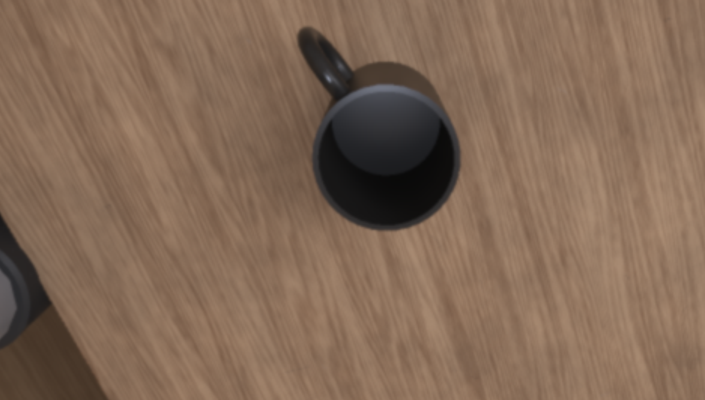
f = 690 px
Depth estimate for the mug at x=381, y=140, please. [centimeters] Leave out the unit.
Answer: 43.8
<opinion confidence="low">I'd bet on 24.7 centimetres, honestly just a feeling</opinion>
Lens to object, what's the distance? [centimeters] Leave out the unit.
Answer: 43.8
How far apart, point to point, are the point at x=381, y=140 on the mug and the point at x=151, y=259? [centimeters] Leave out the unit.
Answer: 17.4
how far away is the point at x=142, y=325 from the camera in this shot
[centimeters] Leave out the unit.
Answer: 48.8
